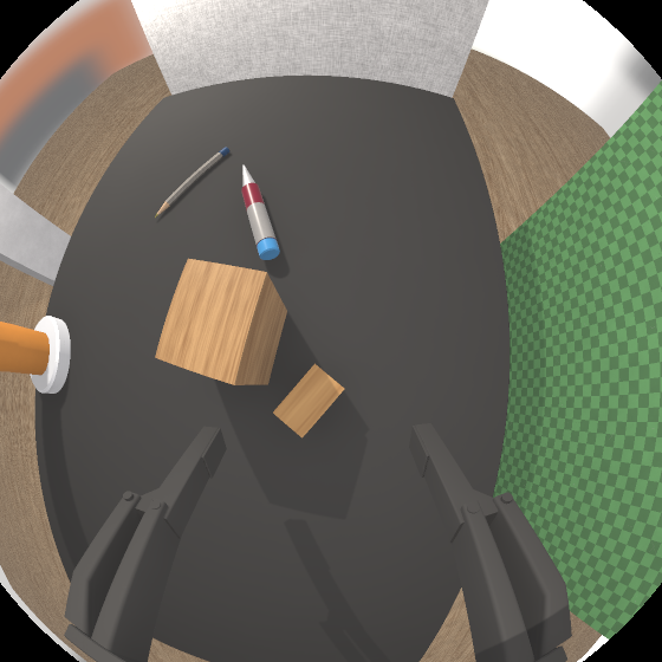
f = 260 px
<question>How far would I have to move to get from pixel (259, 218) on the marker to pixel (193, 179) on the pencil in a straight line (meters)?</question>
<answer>Approximately 0.113 m.</answer>
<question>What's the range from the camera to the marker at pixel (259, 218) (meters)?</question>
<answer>I'd estimate 0.19 m.</answer>
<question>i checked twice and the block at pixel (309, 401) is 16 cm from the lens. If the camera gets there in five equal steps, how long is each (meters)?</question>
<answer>That comes to 0.032 m.</answer>
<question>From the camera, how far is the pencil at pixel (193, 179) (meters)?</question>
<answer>The camera is 0.217 m from the pencil at pixel (193, 179).</answer>
